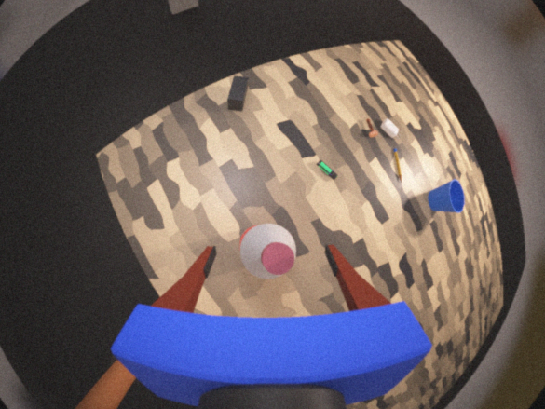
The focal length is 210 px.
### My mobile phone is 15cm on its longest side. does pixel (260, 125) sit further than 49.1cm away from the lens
No.

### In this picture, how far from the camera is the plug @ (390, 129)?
In camera coordinates, the plug @ (390, 129) has a depth of 45.5cm.

